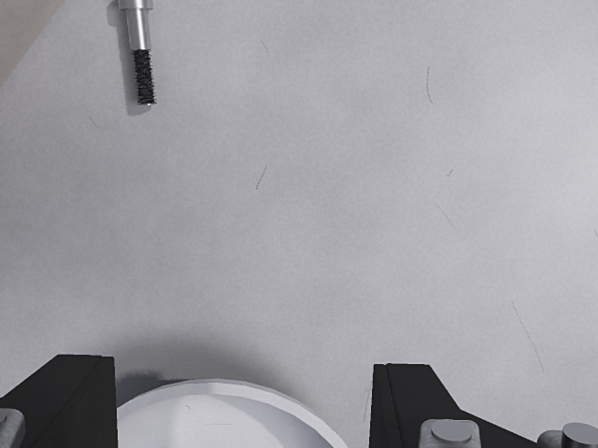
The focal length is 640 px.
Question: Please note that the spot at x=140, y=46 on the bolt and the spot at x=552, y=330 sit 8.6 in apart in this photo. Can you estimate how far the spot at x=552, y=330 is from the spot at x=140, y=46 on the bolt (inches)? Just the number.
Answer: 8.6

